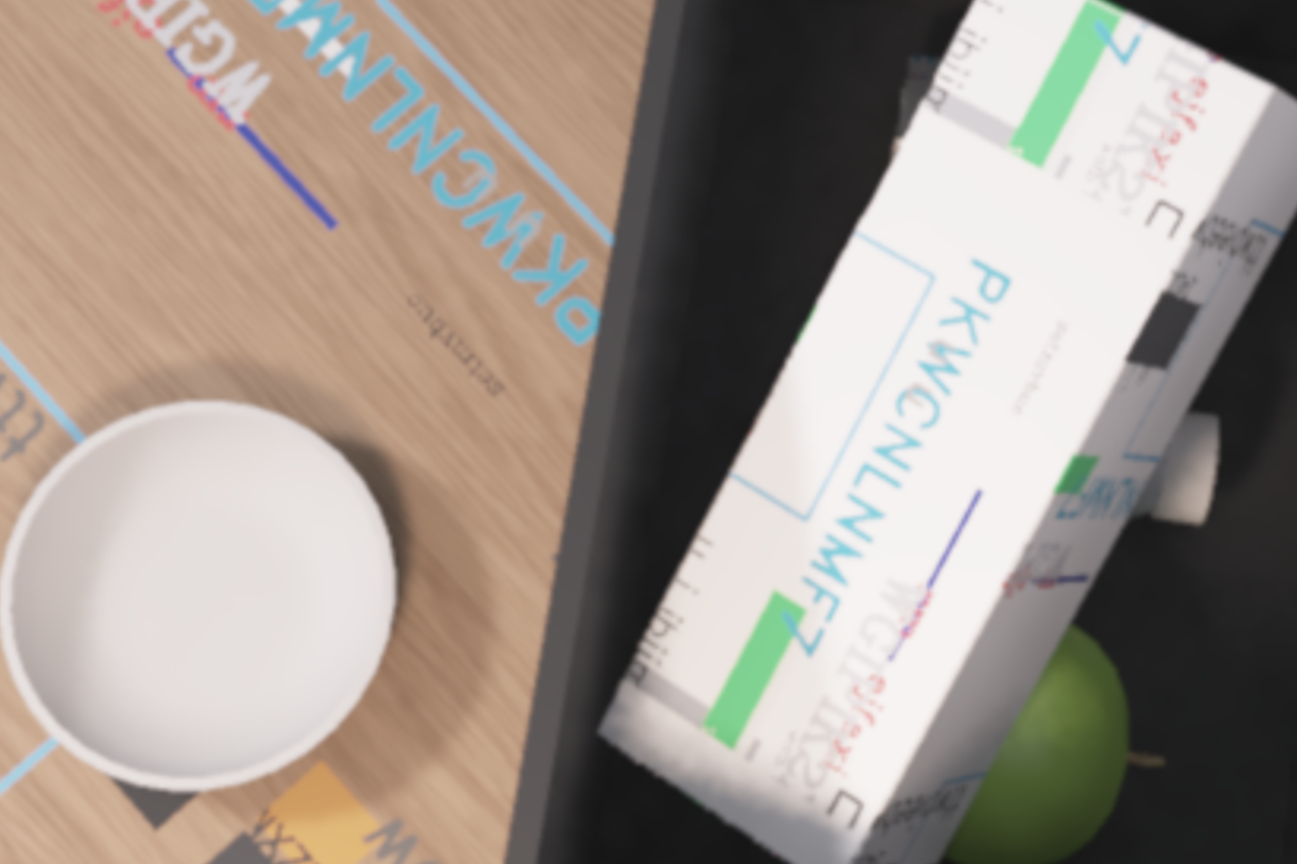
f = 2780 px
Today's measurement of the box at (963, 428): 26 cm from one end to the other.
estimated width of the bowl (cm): 13.5
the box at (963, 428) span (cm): 26
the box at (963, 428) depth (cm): 79.5
